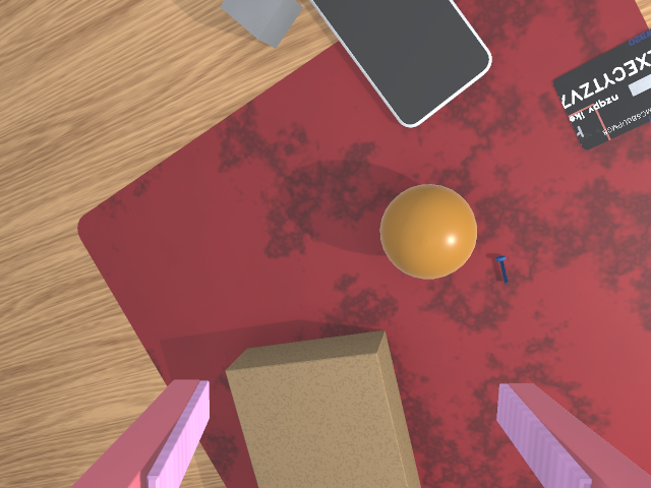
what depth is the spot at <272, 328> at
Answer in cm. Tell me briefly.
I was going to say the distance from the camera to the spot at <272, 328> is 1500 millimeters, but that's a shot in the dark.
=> Roughly 42 cm from the viewpoint.
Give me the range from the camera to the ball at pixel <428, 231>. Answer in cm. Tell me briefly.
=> Approximately 30.1 cm.
